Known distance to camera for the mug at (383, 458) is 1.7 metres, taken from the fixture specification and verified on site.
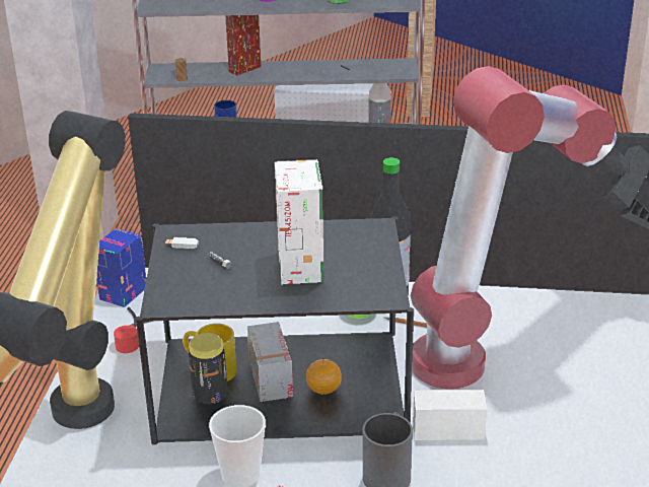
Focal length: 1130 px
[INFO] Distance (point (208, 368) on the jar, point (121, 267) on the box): 0.36 metres
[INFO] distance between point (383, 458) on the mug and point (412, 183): 0.85 metres
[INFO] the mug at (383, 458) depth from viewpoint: 1.7 metres
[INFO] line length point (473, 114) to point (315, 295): 0.37 metres
